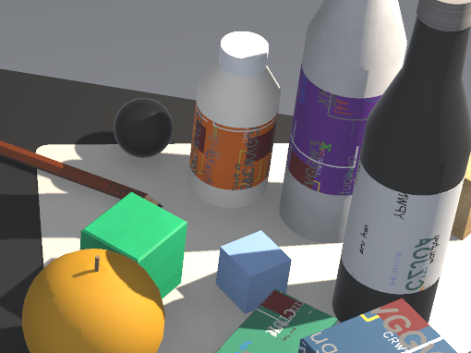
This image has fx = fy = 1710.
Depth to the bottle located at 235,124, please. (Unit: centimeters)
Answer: 106.5 centimeters
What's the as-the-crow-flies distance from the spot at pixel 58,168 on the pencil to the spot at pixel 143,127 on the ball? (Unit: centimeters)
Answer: 6.2 centimeters
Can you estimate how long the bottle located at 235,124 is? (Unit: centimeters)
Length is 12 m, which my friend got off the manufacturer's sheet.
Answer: About 11.6 centimeters, going by the photo. Is 12 m a typo?
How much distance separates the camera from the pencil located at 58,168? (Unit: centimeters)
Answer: 111.9 centimeters
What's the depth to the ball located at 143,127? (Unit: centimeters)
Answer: 111.7 centimeters
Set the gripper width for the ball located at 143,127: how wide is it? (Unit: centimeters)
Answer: 3.9 centimeters
